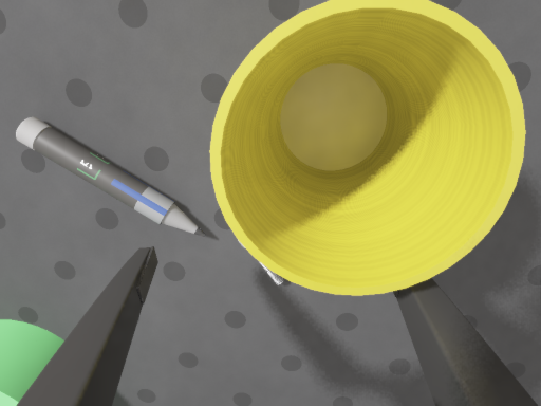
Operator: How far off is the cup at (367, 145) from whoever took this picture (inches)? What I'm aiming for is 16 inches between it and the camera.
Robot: 7.2 inches
